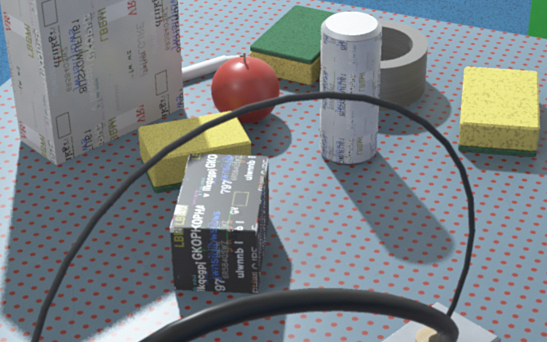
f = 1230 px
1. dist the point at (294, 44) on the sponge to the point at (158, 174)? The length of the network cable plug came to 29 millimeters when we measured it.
256 millimeters
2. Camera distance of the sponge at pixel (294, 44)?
1263 millimeters
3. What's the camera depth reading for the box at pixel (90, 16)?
1088 millimeters
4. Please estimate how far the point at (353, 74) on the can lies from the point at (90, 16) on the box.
240 millimeters
